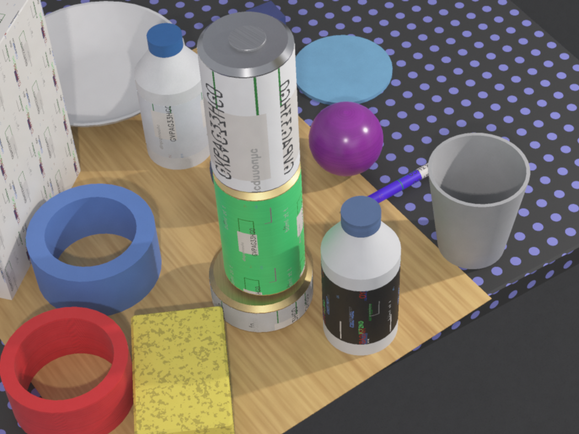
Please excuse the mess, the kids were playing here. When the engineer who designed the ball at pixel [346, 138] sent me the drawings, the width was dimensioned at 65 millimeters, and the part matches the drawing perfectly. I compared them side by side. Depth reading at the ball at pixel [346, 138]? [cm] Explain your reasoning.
Physical size = 6.5 cm (as stated)
Edge pixels: (309, 138), (382, 138)
Apparent size = 382 − 309 = 73 px
Focal length ≈ 1280 px
Distance from the camera = focal length × physical size ÷ apparent size = 1280 × 6.5 ÷ 73 = 114.0 cm
